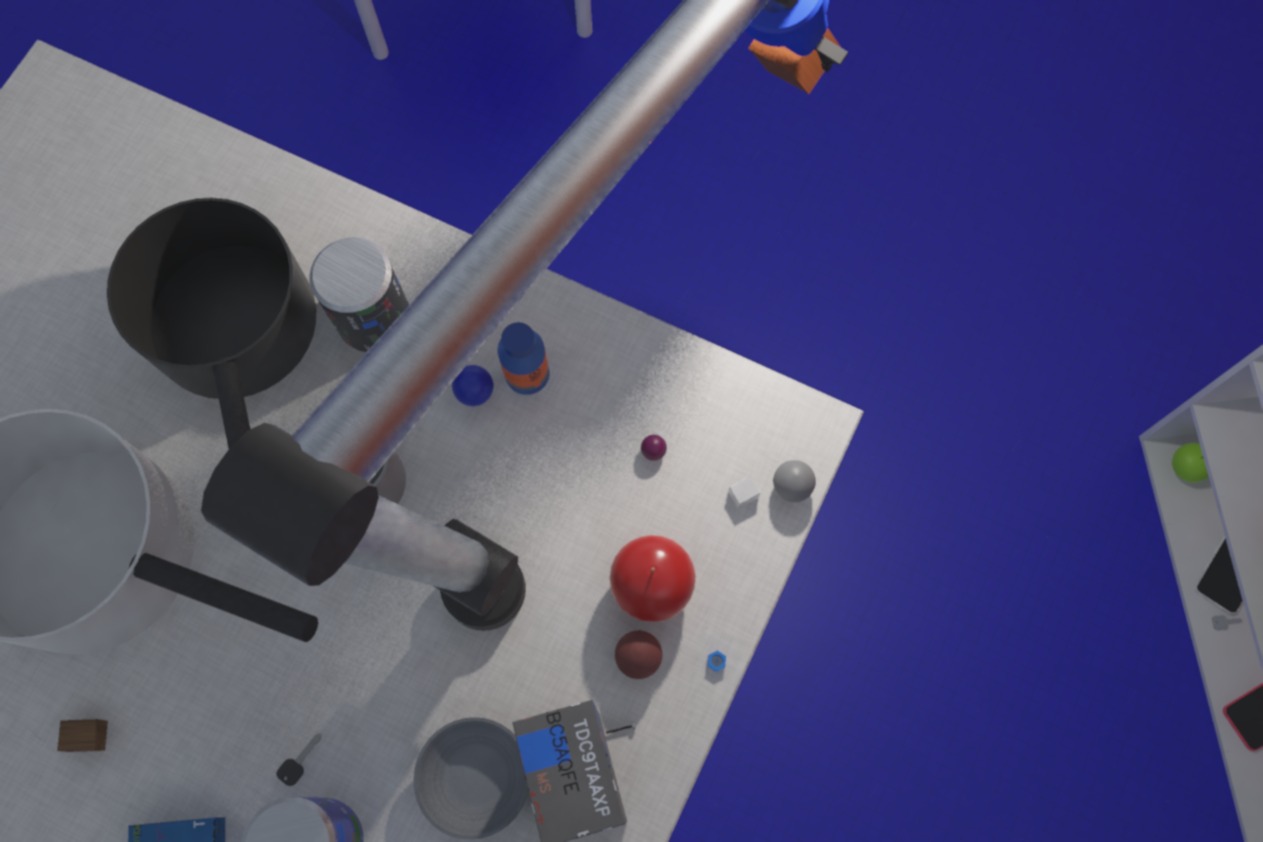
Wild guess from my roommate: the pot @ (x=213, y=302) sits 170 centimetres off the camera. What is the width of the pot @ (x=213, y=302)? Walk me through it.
Distance from the camera ~ 115.0 cm
Edge pixels: (142, 222), (286, 374)
Span in pixels = sqrt((286 - 142)**2 + (374 - 222)**2) = 209 px
Focal length ~ 1220 px
Real span = distance from the camera * span in pixels / focal length = 115.0 * 209 / 1220 = 19.7 cm
